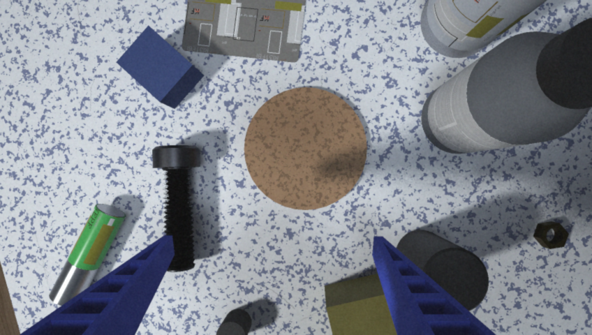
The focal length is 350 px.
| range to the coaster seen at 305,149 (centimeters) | 24.9 |
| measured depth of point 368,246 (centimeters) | 24.9 |
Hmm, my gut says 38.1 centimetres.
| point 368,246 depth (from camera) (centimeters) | 24.9 |
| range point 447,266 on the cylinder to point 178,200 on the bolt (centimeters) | 16.7 |
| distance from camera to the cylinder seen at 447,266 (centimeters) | 18.5 |
